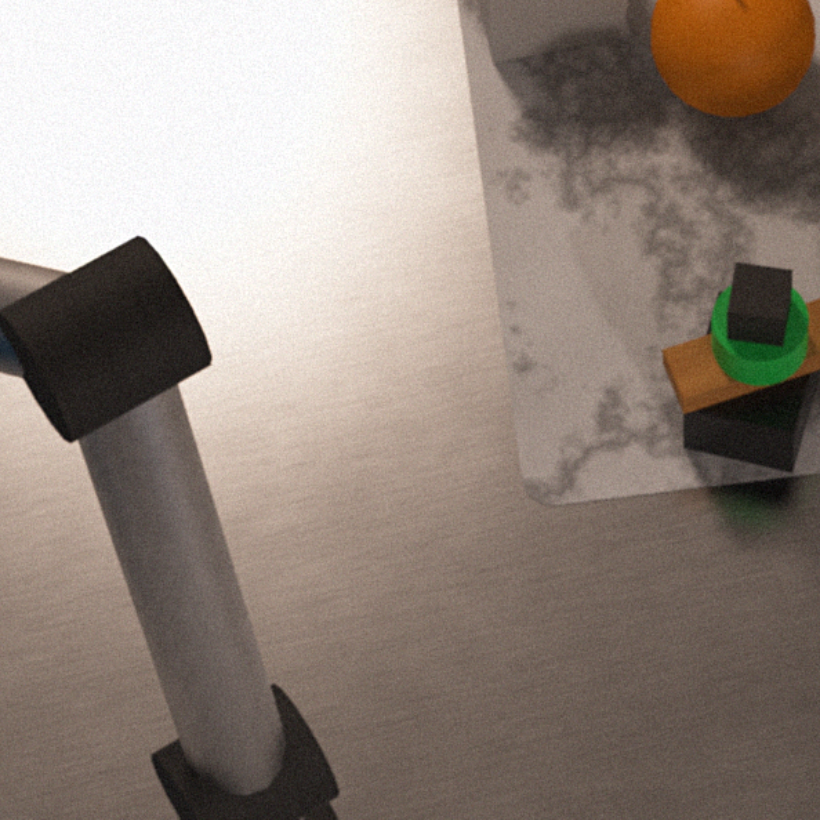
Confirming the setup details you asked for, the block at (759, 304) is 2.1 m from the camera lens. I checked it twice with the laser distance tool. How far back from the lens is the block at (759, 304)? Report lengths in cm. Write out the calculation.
Distance from the camera = 210.0 cm, as given
So the depth is 210.0 cm.
